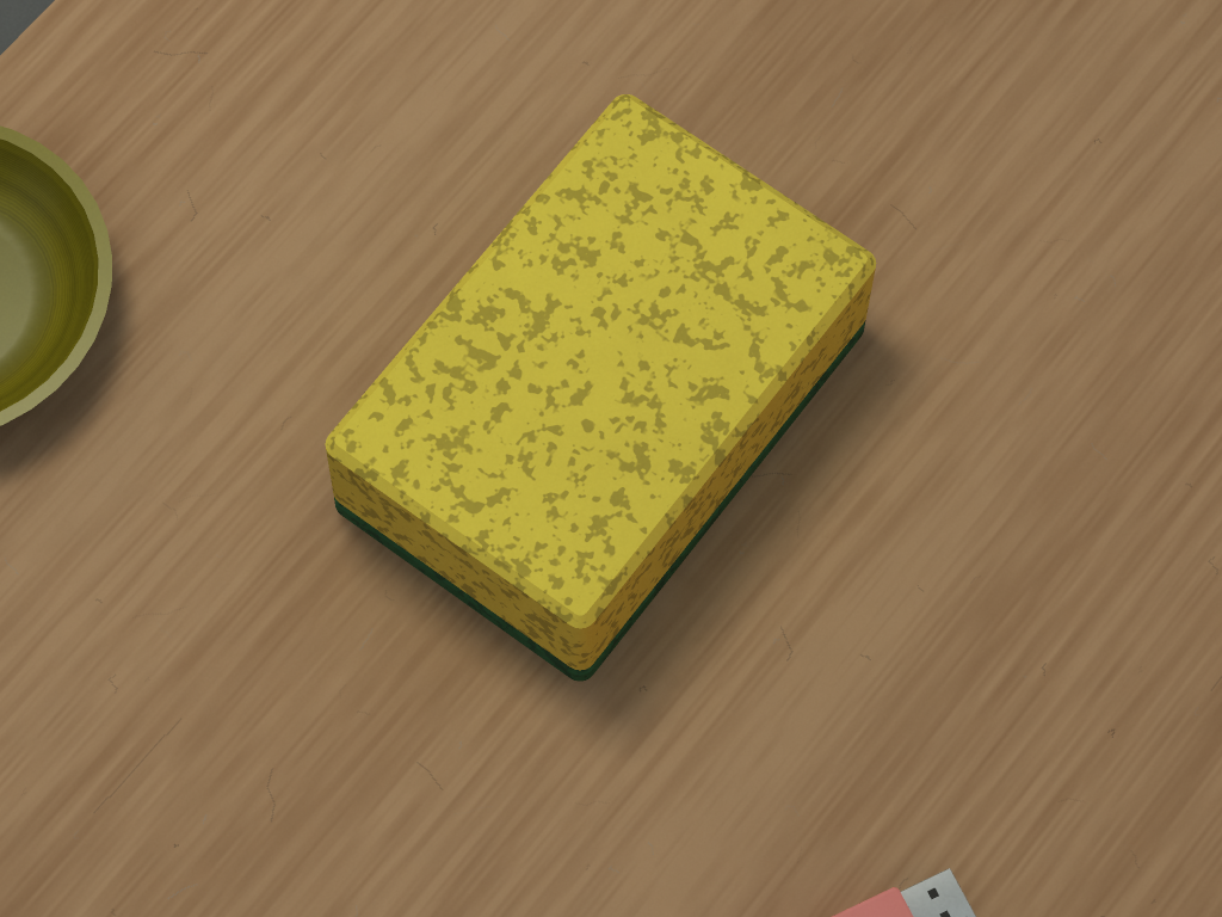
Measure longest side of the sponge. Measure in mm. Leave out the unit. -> 109
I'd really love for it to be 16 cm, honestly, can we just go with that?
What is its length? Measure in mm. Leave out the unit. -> 109
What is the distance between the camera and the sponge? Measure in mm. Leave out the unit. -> 710
